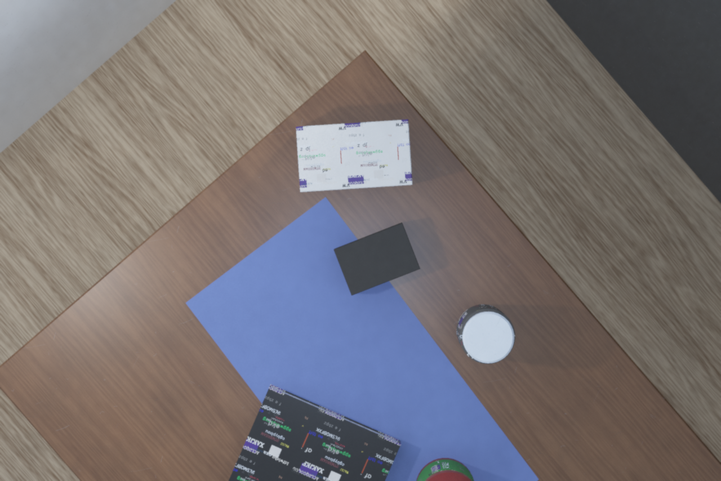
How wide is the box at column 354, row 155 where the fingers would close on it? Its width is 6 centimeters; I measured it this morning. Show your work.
Real span ≈ 6.0 cm (your figure)
So the width is 6.0 cm.
